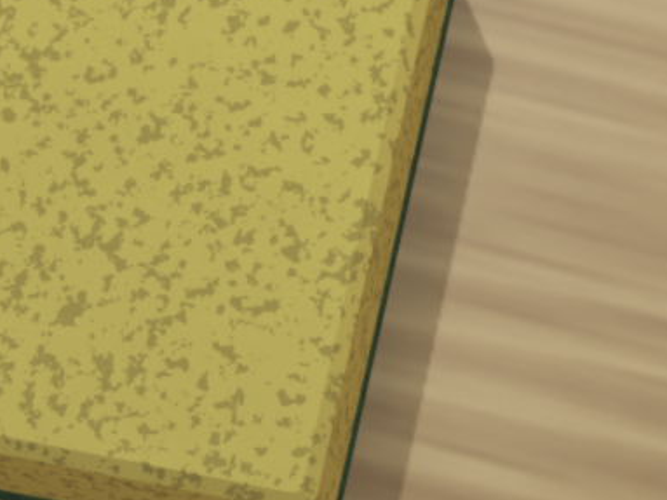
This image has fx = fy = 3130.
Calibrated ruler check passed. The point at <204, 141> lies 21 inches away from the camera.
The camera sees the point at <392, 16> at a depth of 21 inches.
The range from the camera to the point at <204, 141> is 21 inches.
